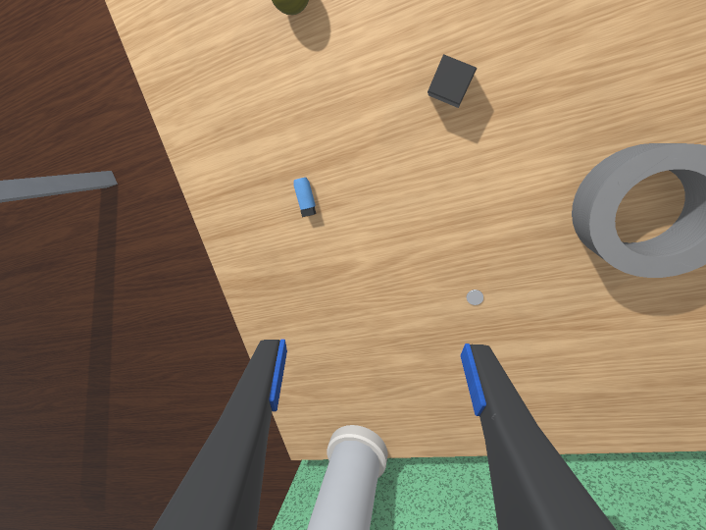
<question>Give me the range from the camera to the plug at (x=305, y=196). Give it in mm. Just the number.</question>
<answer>407</answer>
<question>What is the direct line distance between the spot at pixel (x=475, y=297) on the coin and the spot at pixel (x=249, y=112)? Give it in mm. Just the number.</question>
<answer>340</answer>
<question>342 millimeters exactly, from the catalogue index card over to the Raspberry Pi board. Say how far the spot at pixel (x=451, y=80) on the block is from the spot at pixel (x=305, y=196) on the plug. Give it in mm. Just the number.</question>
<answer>191</answer>
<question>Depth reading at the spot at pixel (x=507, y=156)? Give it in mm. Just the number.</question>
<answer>358</answer>
